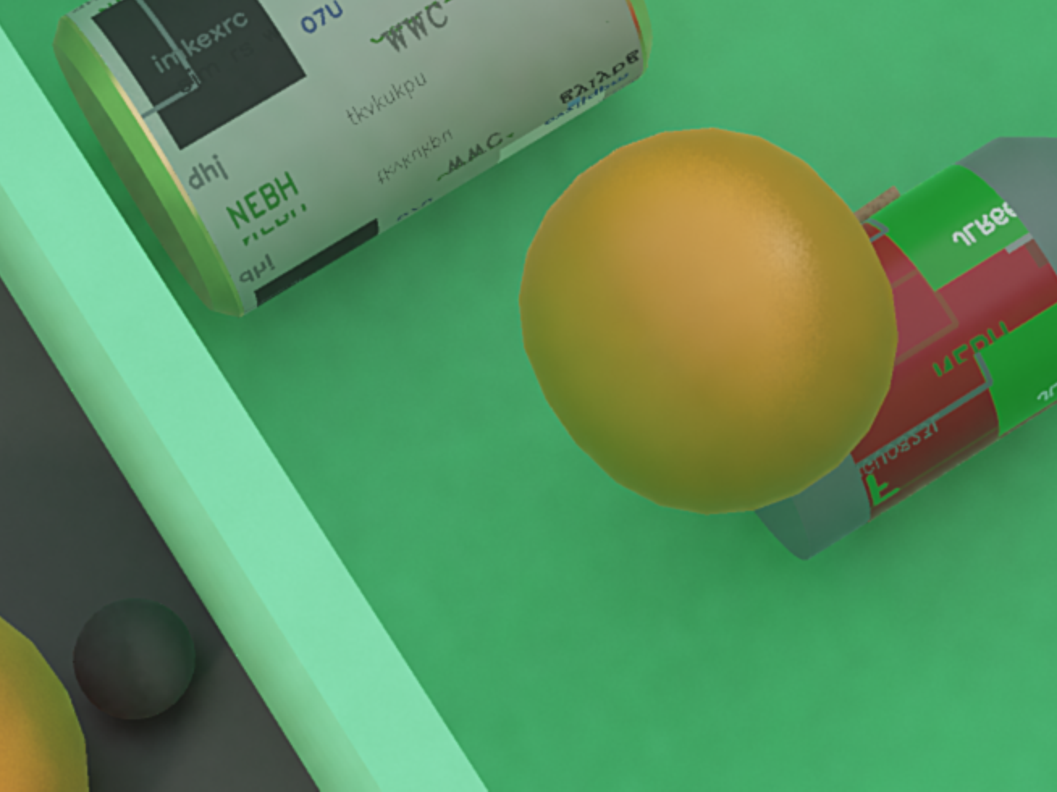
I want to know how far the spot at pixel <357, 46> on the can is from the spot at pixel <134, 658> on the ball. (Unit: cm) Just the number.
13.5
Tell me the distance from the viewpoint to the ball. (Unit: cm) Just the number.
79.1
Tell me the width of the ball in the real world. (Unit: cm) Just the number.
2.5
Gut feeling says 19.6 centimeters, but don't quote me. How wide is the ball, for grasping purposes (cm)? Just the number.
2.5
